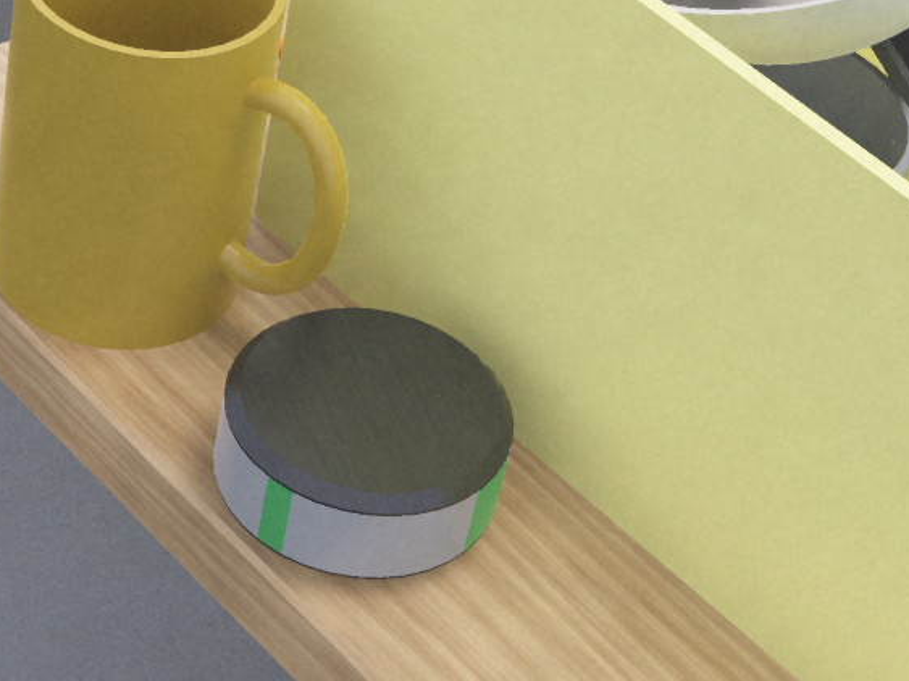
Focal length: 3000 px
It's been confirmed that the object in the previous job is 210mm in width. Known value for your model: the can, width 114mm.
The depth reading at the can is 1179mm.
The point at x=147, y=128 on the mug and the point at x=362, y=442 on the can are 151mm apart.
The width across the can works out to 114mm.
